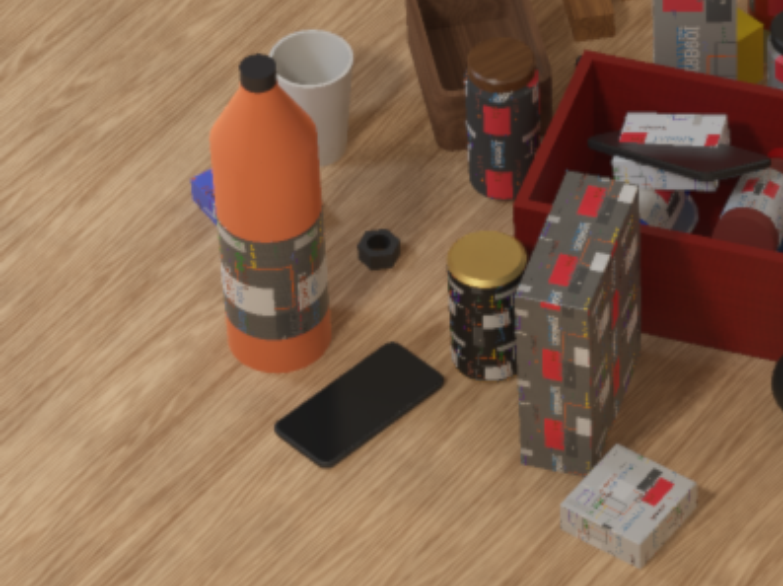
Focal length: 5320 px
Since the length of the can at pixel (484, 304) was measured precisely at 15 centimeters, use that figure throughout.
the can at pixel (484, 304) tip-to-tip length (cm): 15
